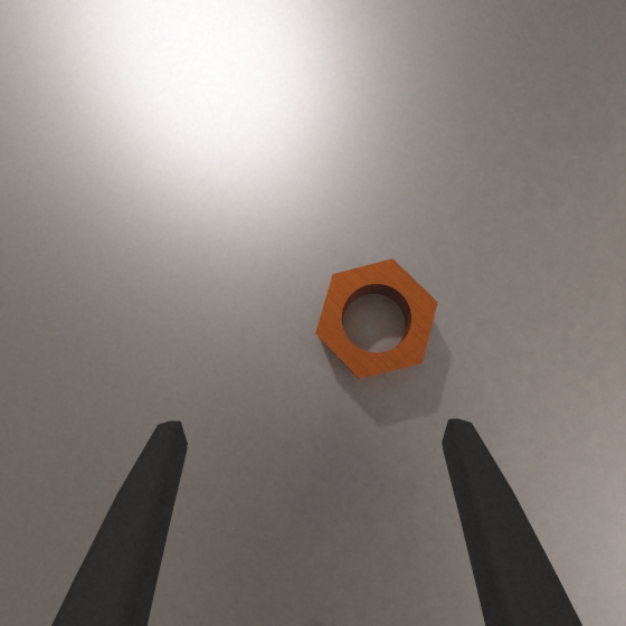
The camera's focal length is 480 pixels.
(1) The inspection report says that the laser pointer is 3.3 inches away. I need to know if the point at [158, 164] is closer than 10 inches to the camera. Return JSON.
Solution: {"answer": true}
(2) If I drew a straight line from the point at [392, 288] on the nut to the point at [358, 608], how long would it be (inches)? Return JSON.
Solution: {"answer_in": 4.6}
